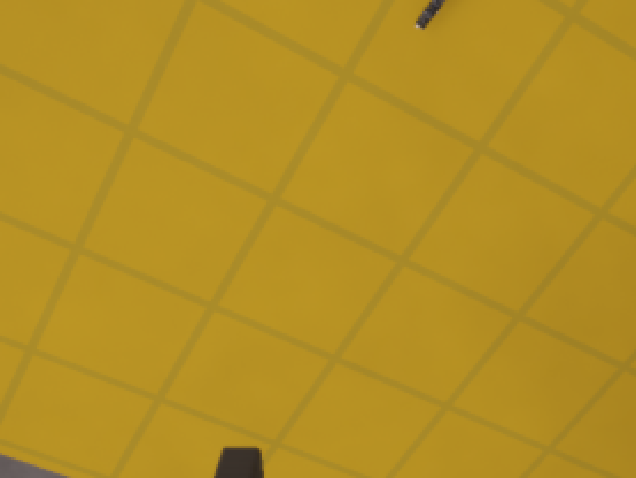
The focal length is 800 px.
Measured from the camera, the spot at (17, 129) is 26.7 cm away.
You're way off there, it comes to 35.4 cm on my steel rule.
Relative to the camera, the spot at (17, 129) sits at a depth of 35.4 cm.
